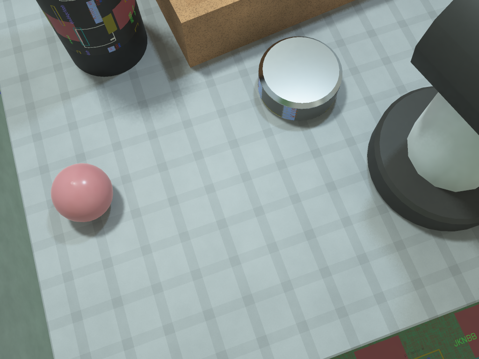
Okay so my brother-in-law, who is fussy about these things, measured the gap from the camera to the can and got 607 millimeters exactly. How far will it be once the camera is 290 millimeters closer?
317 millimeters
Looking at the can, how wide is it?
109 millimeters
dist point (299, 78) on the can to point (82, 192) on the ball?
308 millimeters
